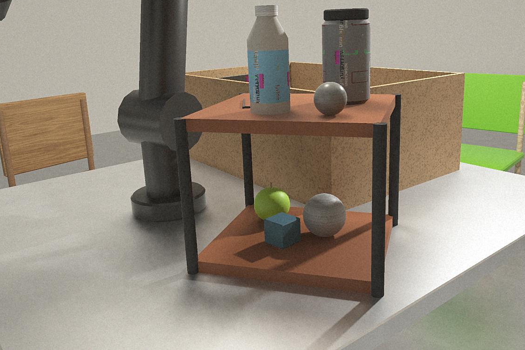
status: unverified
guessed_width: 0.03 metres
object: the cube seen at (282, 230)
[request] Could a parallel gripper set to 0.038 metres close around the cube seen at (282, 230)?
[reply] No.
